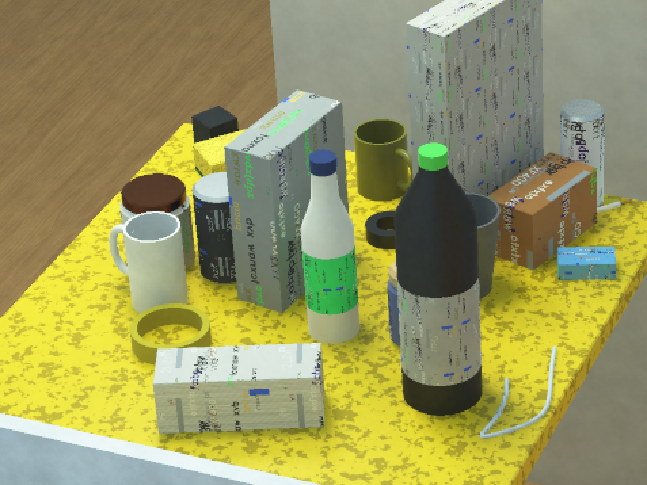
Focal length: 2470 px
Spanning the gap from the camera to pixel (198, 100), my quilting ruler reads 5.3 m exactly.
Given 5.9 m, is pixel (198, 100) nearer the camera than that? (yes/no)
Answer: Yes
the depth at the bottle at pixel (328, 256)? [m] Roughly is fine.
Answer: 3 m
